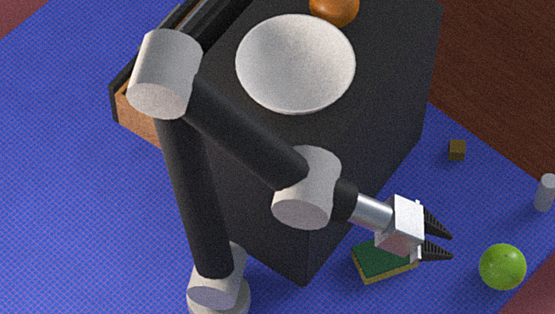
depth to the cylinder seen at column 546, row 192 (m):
2.6
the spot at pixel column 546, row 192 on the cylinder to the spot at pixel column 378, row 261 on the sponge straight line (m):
0.3
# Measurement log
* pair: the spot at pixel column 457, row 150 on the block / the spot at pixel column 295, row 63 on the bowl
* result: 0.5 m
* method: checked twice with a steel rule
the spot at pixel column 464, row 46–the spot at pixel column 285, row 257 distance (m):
0.9
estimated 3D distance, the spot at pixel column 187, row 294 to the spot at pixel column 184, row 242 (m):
0.2
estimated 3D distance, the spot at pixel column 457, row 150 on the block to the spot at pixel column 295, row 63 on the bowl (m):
0.5
